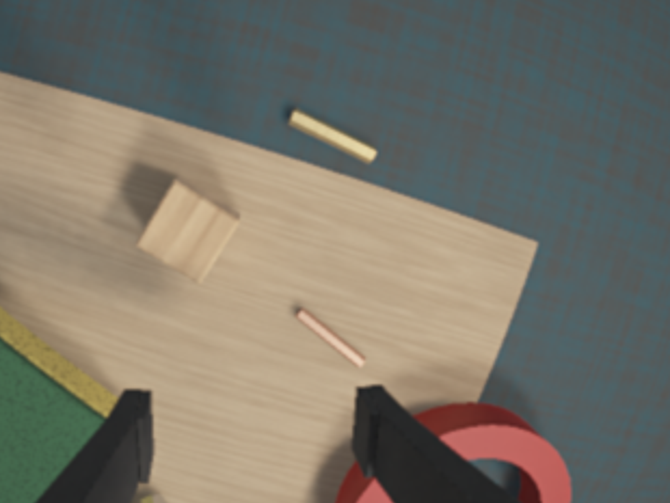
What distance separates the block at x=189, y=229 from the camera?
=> about 195 mm
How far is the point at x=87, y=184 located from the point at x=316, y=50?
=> about 100 mm
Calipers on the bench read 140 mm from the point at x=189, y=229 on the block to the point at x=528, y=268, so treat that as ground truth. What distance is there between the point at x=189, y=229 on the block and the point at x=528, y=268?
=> 140 mm
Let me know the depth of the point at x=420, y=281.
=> about 239 mm
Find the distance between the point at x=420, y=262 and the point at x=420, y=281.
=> about 8 mm
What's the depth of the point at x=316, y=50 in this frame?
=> about 217 mm
